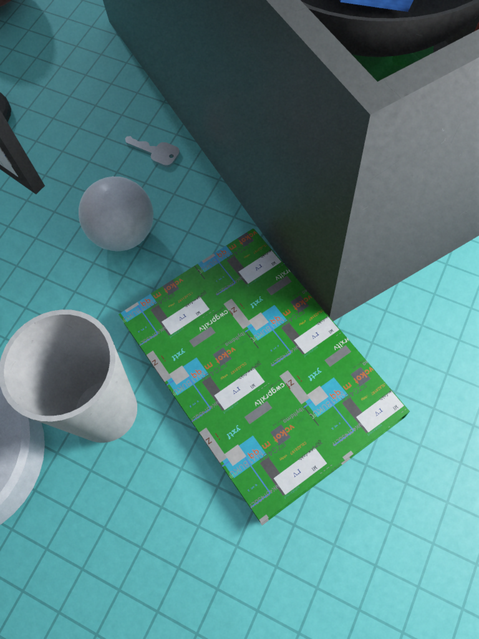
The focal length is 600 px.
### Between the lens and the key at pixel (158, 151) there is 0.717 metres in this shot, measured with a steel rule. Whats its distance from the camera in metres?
Seen from the camera, the key at pixel (158, 151) lies at a depth of 0.717 metres.

